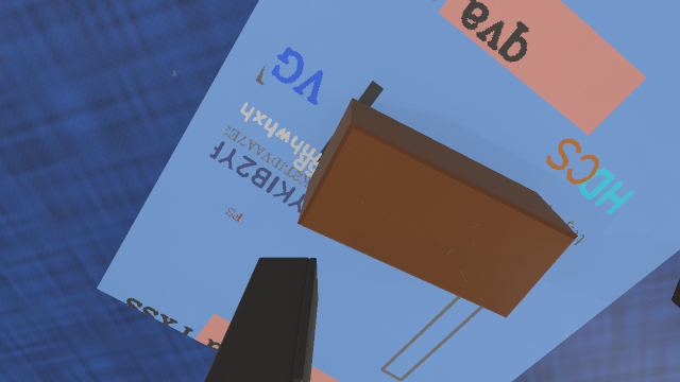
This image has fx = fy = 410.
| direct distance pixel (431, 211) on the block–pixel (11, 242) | 154mm |
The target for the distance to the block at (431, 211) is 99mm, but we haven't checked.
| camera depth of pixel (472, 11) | 101mm |
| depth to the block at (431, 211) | 94mm |
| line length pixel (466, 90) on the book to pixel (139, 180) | 108mm |
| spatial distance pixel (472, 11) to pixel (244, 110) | 63mm |
